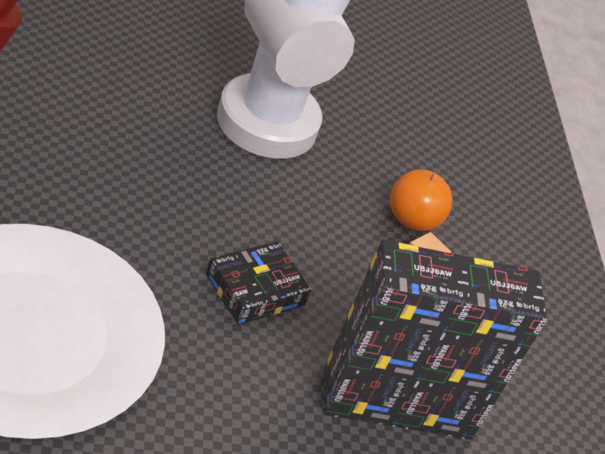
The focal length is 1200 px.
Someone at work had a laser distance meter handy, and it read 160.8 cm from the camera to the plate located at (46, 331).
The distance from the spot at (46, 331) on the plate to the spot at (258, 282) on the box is 30.9 cm.
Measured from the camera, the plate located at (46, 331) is 160.8 cm away.
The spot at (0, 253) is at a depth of 167 cm.
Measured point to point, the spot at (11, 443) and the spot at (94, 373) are 15 cm apart.
